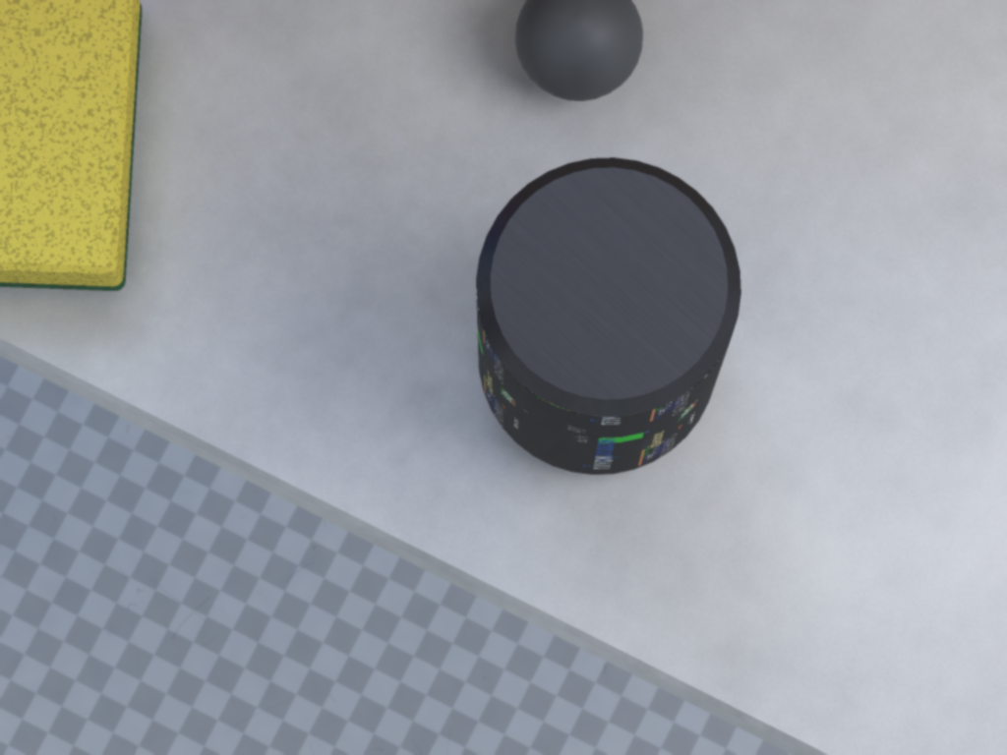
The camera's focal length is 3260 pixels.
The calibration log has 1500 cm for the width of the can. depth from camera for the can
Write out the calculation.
1500 cm can't be right, so I'll go by the picture.
Real span ≈ 7.2 cm
Edge pixels: (477, 316), (738, 316)
Apparent span = 738 - 477 = 261 px
Distance from the camera = focal length · real span / apparent span = 3260 · 7.2 / 261 = 89.9 cm
